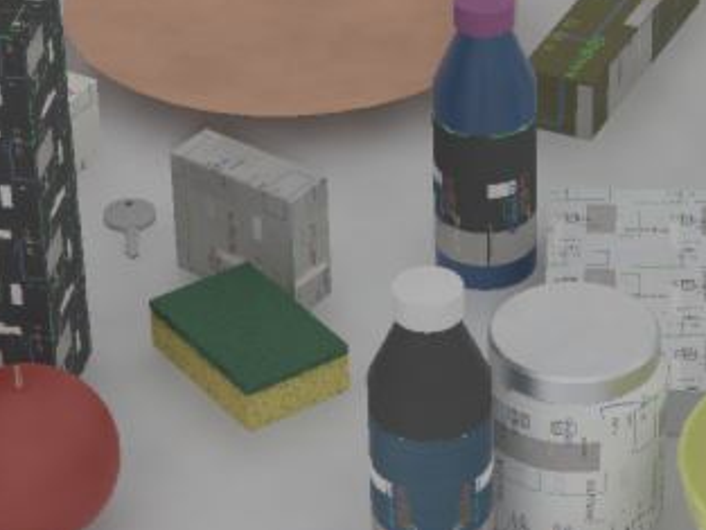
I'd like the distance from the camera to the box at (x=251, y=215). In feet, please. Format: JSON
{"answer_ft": 5.1}

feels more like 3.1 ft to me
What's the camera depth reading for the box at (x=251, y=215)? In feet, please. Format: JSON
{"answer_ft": 5.1}

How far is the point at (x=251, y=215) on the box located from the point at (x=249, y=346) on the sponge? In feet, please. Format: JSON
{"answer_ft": 0.3}

